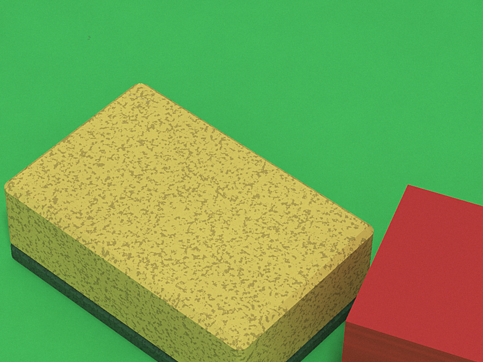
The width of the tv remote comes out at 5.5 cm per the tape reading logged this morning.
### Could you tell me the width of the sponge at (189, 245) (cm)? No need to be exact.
Probably around 7 cm.

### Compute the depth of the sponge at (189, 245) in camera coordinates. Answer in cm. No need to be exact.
I'd estimate 54 cm.

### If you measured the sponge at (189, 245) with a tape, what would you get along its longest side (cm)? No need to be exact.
That's around 10 cm.

